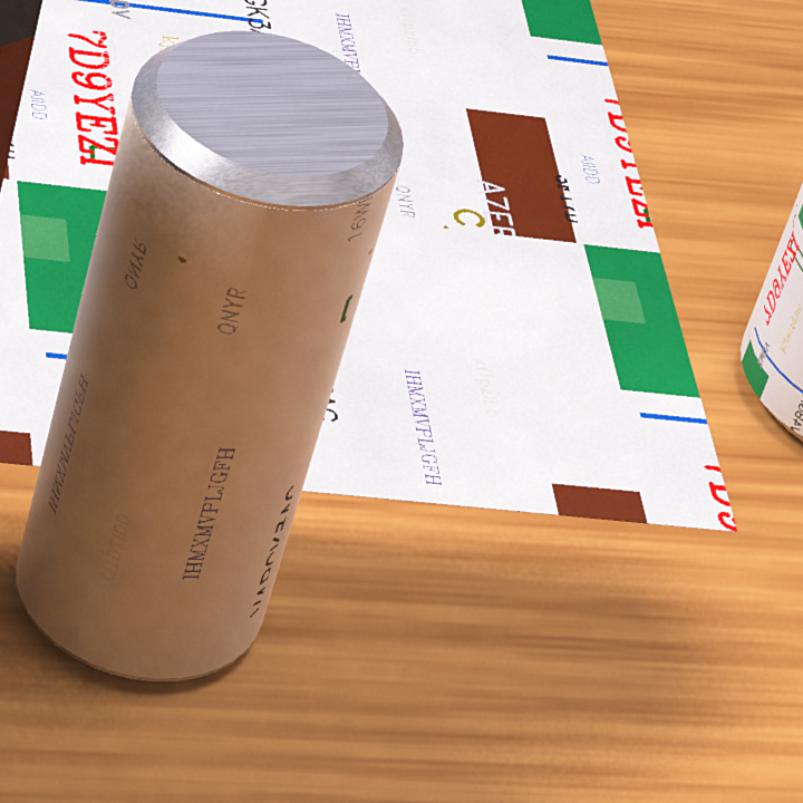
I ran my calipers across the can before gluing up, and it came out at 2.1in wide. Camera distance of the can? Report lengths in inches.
roughly 29.7in
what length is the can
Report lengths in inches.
roughly 5.6in
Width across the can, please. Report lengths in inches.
2.1in
